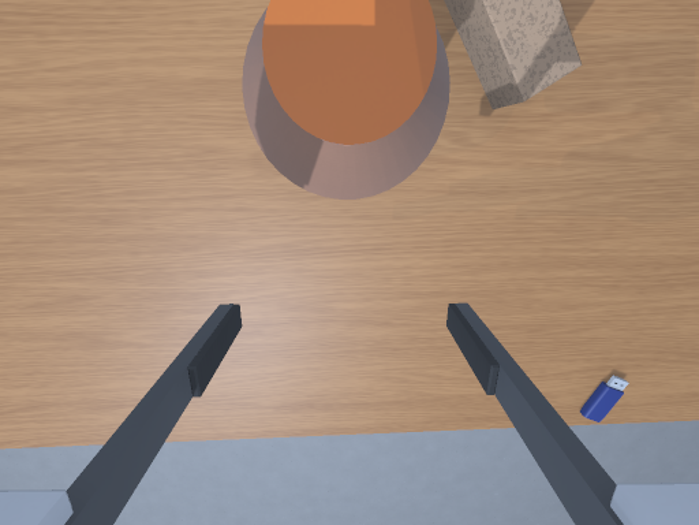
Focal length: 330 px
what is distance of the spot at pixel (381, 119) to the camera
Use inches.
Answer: 2.4 inches.
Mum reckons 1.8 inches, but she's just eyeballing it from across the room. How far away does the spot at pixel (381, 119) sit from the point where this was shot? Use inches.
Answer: Estimated at 2.4 inches.
